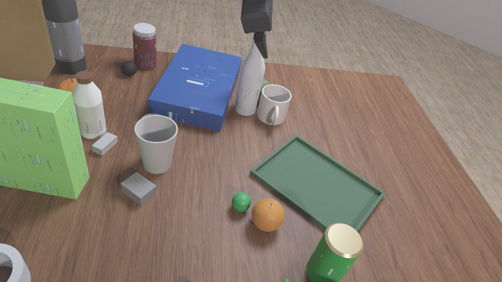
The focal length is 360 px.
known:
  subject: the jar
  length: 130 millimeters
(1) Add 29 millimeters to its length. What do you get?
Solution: Going by the figure you gave, it's 159 millimeters.
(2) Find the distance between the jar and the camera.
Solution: Depth: 992 millimeters.
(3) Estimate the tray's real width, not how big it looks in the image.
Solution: 260 millimeters
